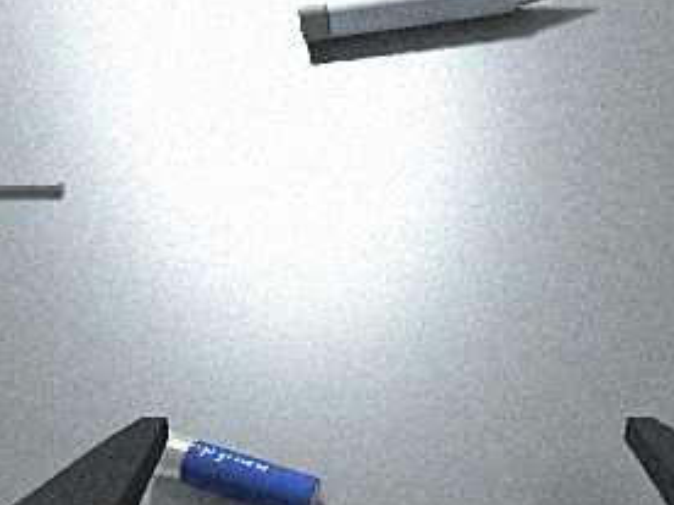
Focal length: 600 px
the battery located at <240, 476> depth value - 147 millimeters
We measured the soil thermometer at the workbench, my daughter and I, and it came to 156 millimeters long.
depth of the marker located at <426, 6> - 243 millimeters
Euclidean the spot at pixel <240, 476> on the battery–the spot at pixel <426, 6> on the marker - 194 millimeters
